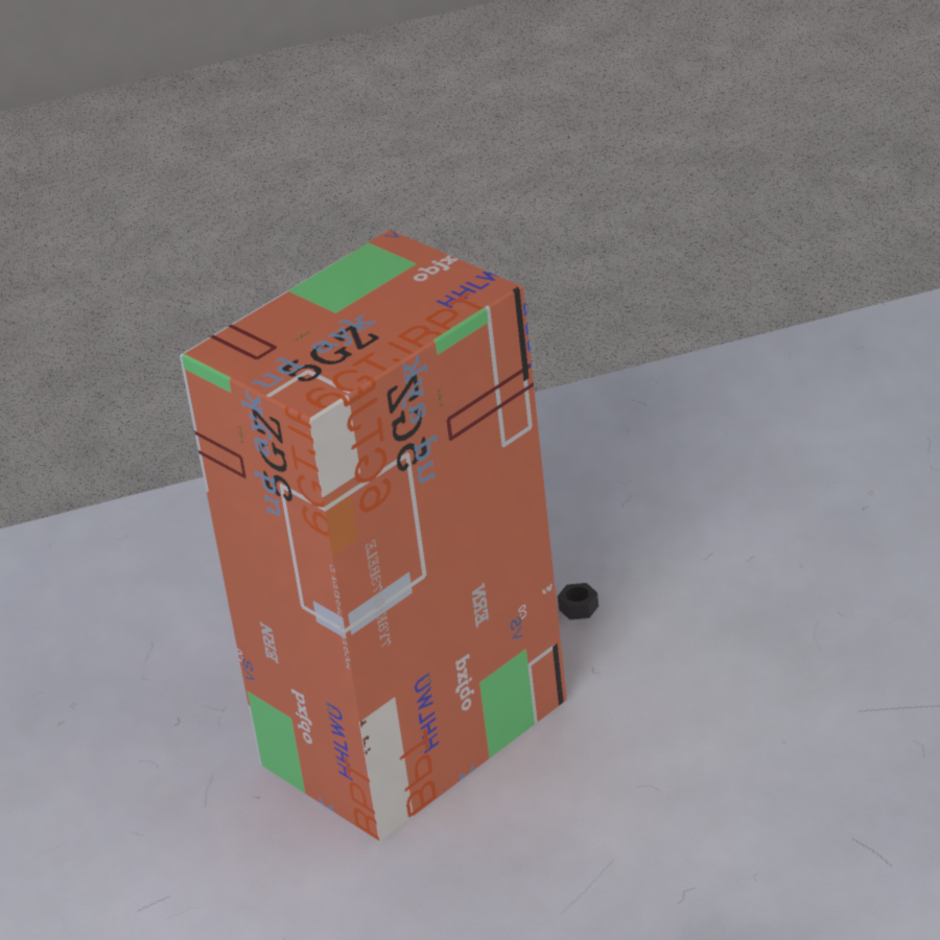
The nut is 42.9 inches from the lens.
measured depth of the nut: 42.9 inches
